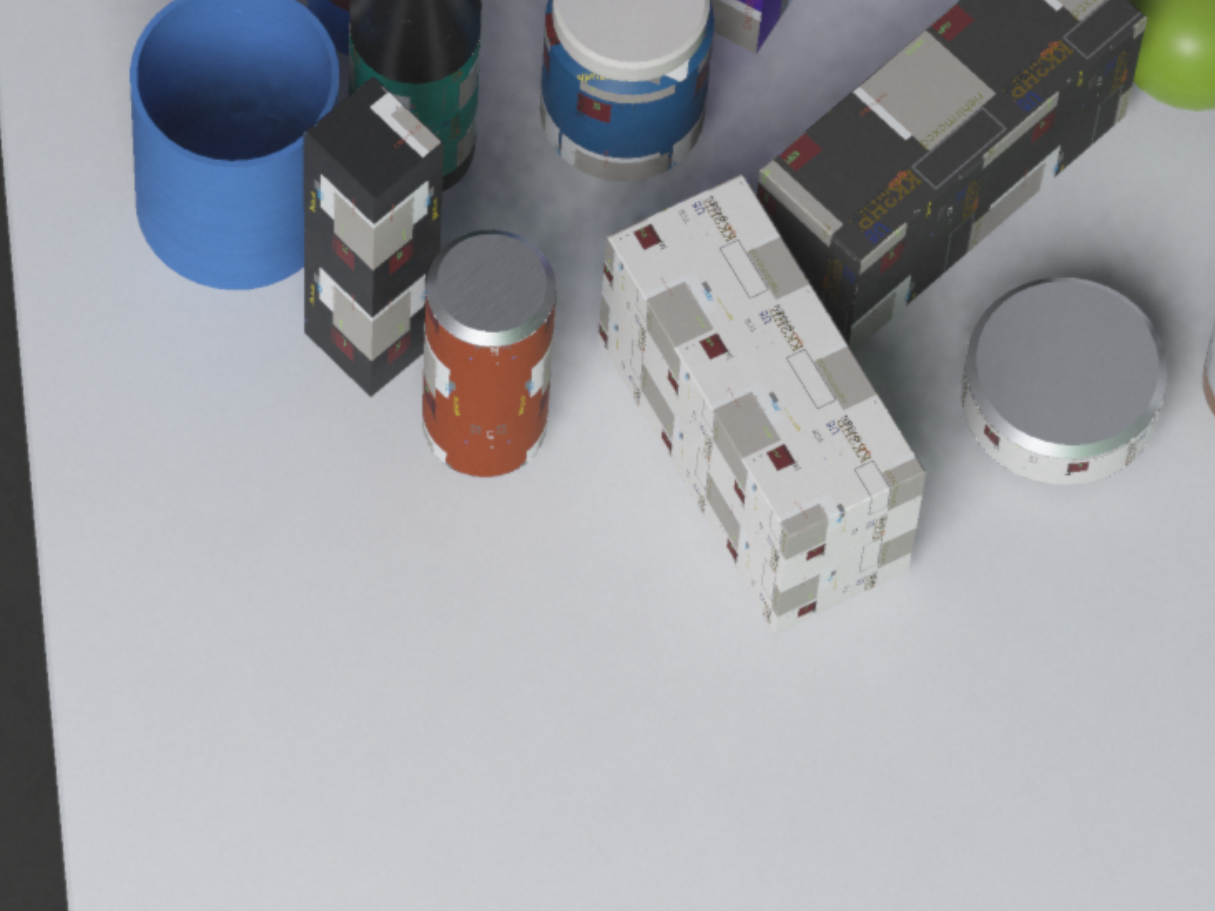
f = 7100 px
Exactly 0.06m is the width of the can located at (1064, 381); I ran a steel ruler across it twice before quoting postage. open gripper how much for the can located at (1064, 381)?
0.06m wide.
